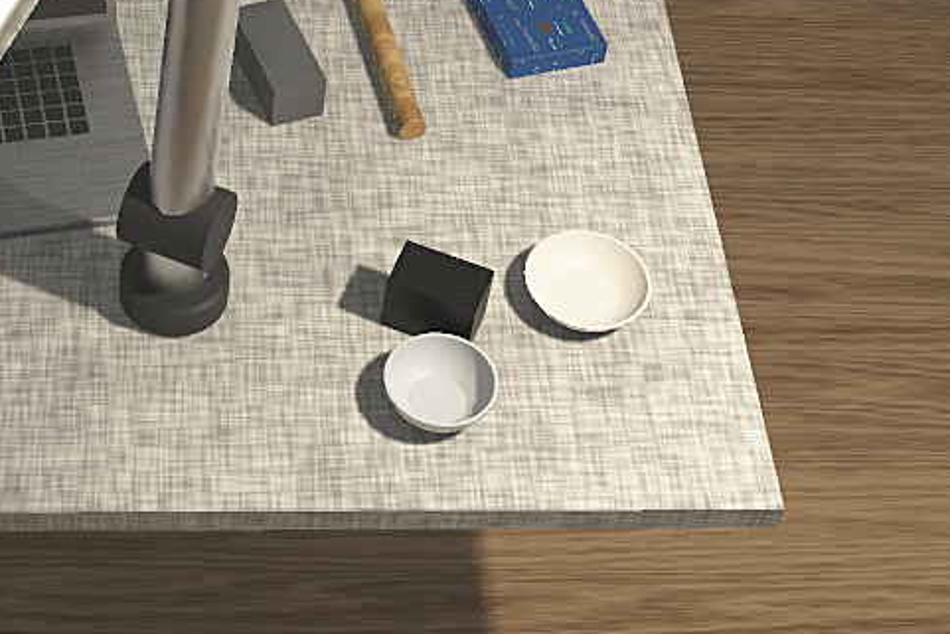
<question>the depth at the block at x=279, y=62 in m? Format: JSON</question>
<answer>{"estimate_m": 1.86}</answer>
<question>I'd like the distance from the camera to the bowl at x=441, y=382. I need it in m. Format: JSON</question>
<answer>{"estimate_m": 1.69}</answer>
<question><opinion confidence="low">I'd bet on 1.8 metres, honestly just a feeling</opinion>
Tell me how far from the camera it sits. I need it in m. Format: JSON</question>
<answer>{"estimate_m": 1.69}</answer>
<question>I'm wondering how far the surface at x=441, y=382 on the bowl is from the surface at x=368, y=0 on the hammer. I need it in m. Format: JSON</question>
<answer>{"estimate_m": 0.43}</answer>
